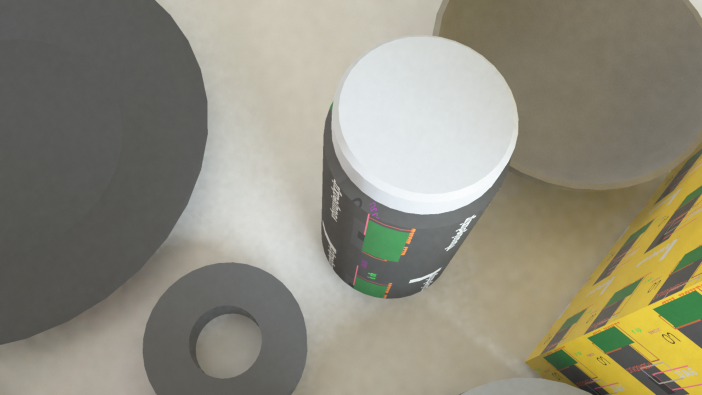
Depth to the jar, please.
21.4cm from the camera.
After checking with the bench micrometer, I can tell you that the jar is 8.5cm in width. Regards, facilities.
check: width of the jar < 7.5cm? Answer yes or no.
No
